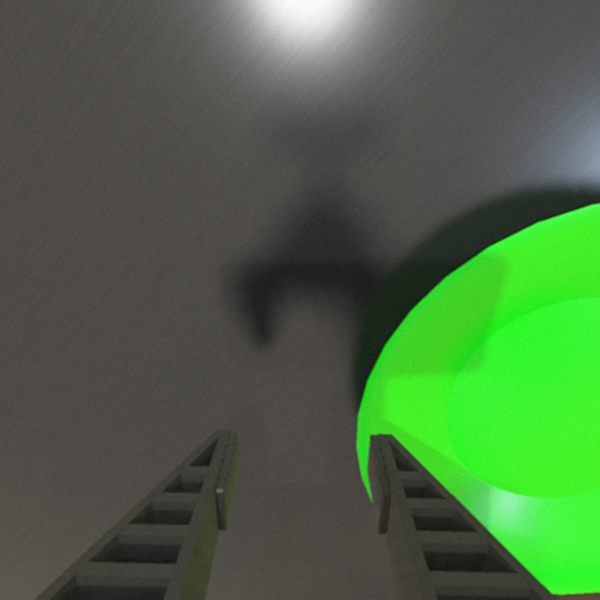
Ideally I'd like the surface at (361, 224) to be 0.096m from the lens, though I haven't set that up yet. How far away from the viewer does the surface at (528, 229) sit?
About 0.103m.
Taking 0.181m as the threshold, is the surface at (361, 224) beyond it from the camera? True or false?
False.
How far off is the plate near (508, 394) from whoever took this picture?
About 0.139m.
